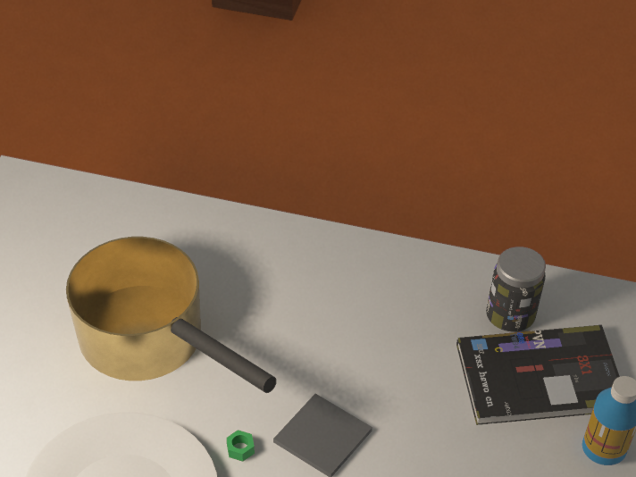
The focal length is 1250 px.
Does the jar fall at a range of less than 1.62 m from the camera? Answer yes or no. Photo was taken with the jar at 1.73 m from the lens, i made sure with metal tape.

No.

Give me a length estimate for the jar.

0.12 m.

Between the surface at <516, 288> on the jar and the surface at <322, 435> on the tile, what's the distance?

0.34 m.

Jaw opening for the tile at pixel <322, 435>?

0.1 m.

